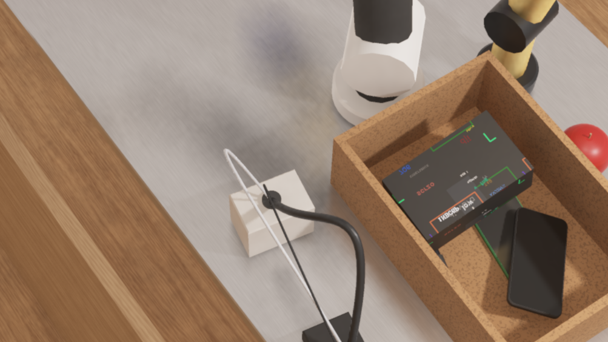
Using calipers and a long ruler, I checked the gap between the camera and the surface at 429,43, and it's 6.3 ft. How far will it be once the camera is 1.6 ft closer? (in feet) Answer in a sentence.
That would be 4.7 ft.
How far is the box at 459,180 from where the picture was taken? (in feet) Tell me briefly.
Depth: 5.5 ft.
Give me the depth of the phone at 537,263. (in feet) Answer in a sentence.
It's 5.6 ft away.
